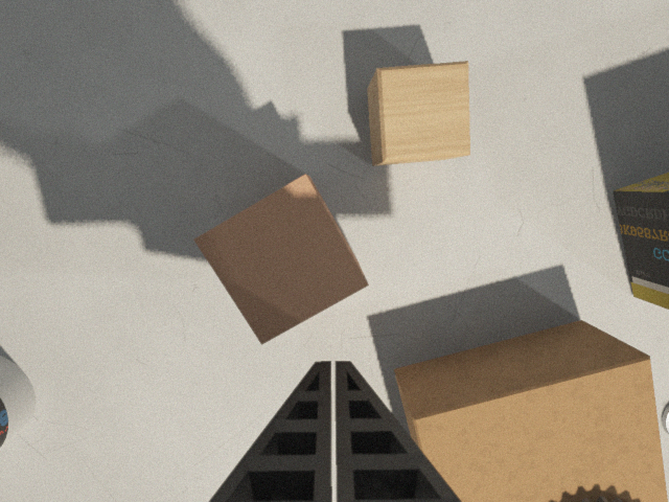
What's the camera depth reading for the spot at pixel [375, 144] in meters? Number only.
0.14

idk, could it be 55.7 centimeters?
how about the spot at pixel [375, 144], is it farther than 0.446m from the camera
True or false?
false

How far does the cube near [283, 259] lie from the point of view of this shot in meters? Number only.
0.12

